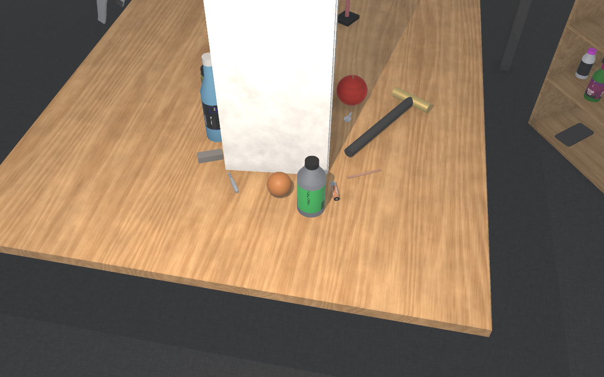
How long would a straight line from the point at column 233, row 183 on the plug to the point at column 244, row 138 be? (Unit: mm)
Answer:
roughly 109 millimeters
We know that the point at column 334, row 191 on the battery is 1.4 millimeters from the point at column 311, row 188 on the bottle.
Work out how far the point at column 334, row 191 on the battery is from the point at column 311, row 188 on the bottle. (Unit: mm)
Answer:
1.4 millimeters can't be right. It looks like about 118 millimeters.
